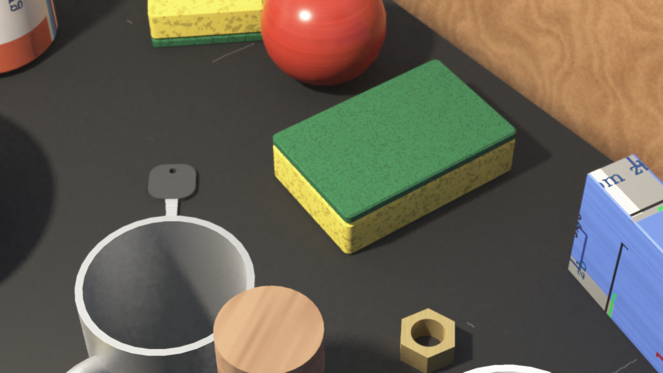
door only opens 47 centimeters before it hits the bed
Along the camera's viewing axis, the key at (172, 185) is 69.5 centimeters out.
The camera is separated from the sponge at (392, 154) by 67.1 centimeters.
